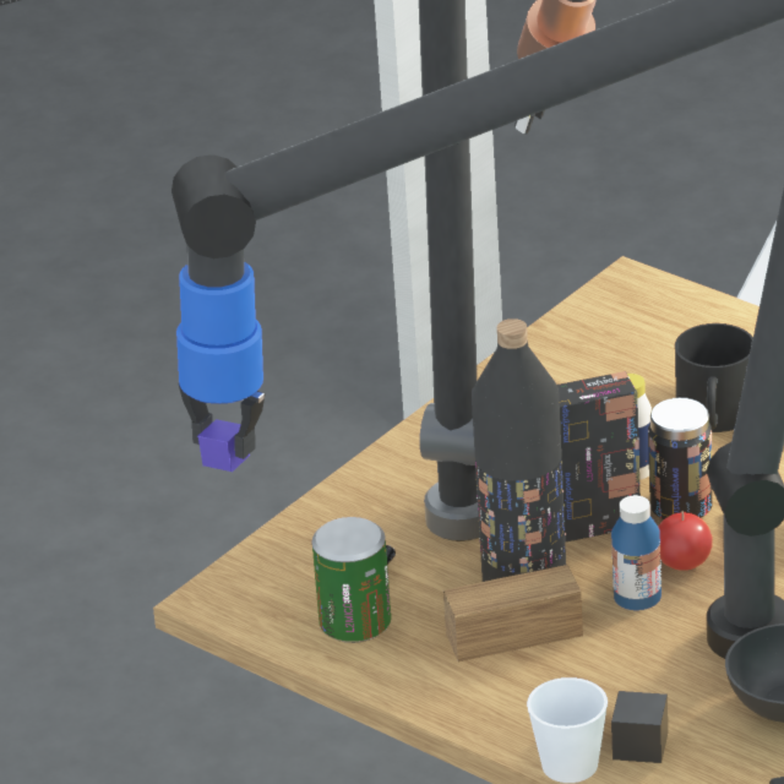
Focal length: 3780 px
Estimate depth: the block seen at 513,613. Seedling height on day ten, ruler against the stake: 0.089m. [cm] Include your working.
Real span ≈ 14.0 cm
Edge pixels: (446, 626), (581, 599)
Span in pixels = sqrt((581 - 446)^2 + (626 - 599)^2) = 138 px
Distance = focal length * real span / span in pixels = 3780 * 14.0 / 138 = 383.5 cm
